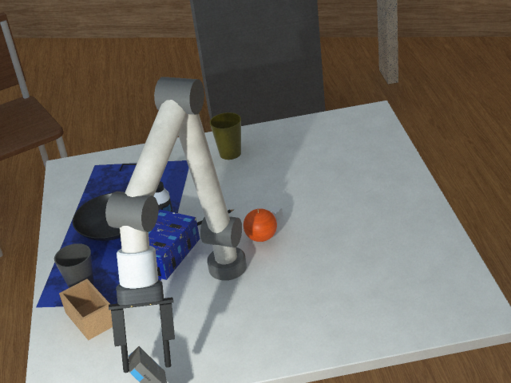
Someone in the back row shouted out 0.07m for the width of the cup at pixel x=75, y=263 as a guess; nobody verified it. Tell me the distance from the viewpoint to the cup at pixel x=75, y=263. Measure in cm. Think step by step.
Physical span ≈ 7.2 cm
Edges: (57, 267), (91, 263)
Span in the image = sqrt((91 - 57)^2 + (267 - 263)^2) = 34 px
Focal length ≈ 840 px
Depth = focal length * physical span / span in the image = 840 * 7.2 / 34 = 177.9 cm
